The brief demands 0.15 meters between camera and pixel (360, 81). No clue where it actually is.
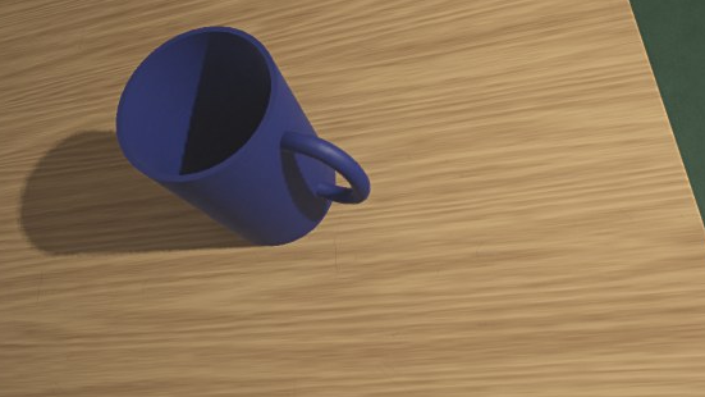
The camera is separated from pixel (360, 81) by 0.339 meters.
